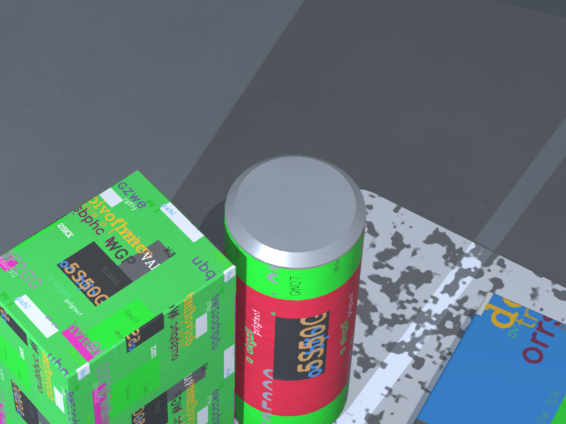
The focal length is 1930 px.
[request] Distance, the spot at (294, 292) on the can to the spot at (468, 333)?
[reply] ~8.1 cm
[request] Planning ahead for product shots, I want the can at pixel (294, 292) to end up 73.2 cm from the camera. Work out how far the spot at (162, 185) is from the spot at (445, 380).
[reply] Looks like 20.4 cm.
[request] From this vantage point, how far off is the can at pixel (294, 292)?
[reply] Its depth is about 71.8 cm.
